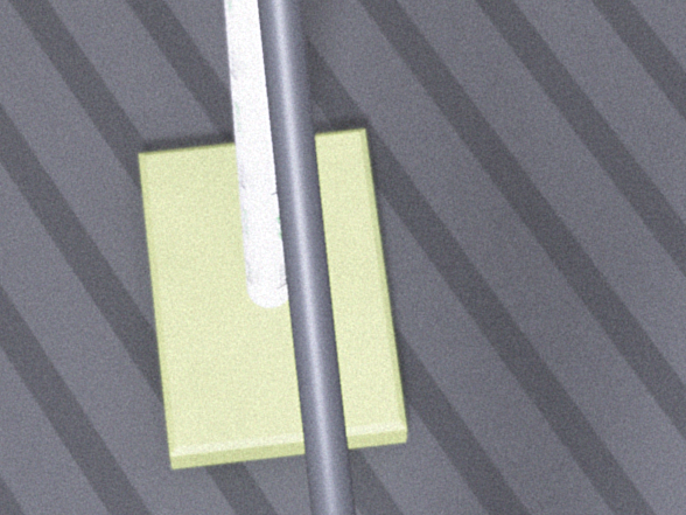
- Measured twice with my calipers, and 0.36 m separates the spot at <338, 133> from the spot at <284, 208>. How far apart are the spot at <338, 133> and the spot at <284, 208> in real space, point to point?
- 0.36 m
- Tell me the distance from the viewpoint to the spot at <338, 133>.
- 0.913 m
